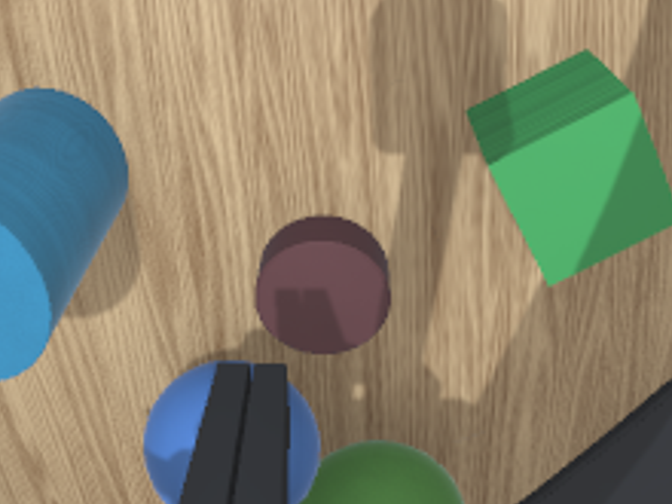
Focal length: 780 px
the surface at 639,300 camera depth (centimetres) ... 29
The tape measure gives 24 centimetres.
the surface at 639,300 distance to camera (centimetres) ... 24
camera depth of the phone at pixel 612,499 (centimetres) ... 27.7
